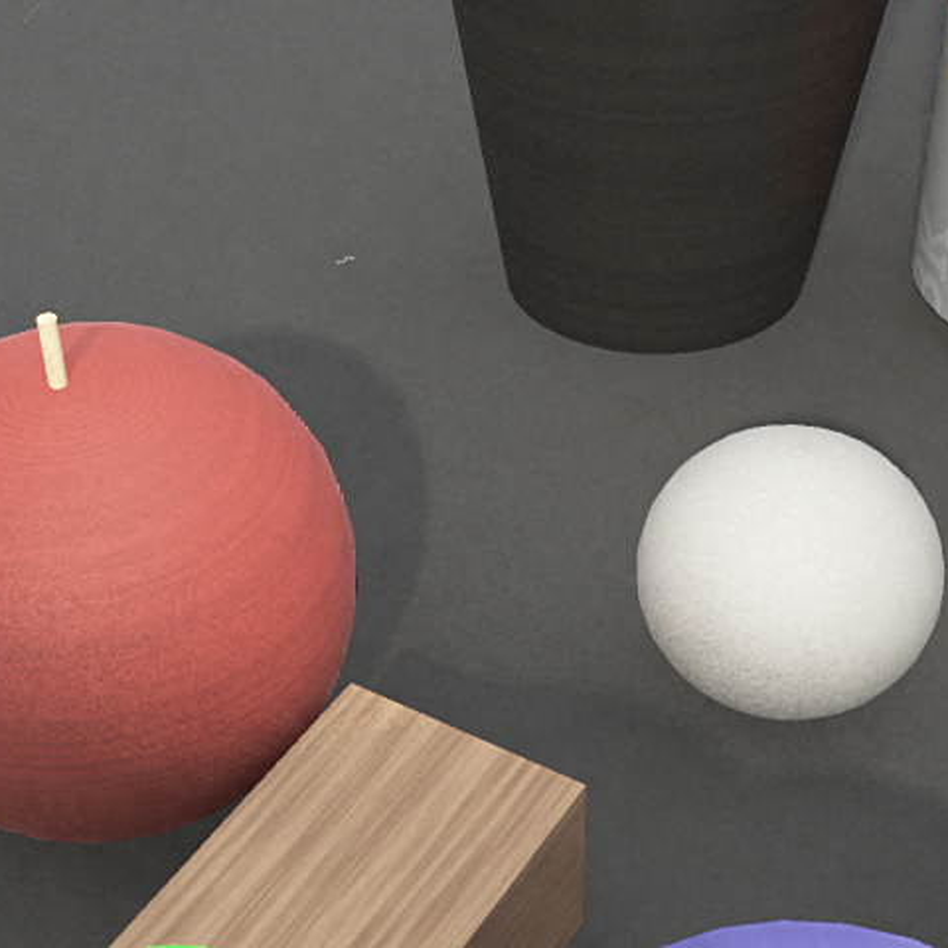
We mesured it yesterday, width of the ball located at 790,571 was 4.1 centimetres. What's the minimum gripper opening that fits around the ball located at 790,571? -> 4.1 centimetres
